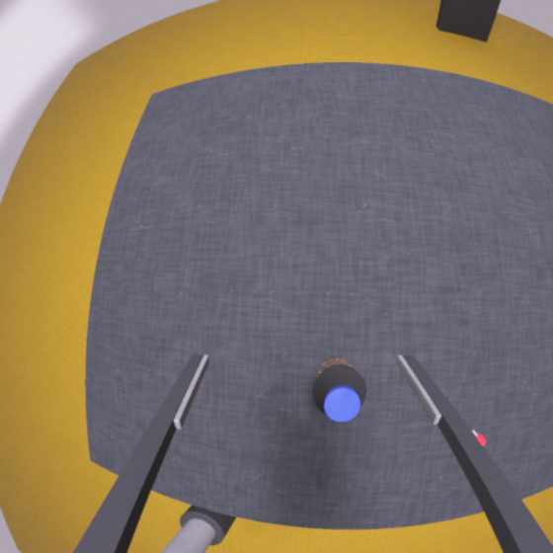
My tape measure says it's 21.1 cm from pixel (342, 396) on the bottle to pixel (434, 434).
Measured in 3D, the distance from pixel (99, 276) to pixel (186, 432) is 28.6 cm.
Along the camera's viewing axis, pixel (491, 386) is 24.9 cm out.
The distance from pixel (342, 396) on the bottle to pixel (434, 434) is 21.1 cm.
